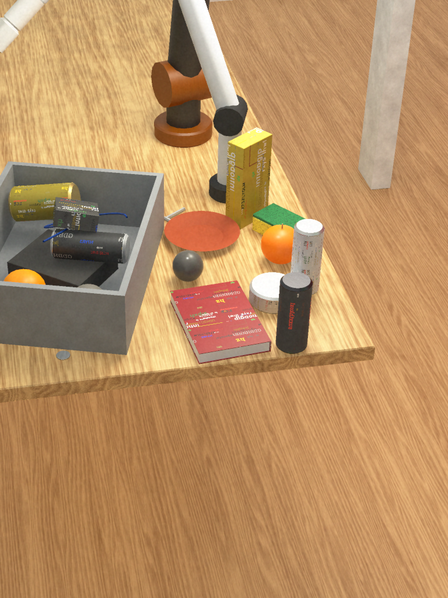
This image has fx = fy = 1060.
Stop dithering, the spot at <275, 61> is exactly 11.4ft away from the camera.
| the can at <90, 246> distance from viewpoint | 4.9ft. |
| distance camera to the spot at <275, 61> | 11.4ft. |
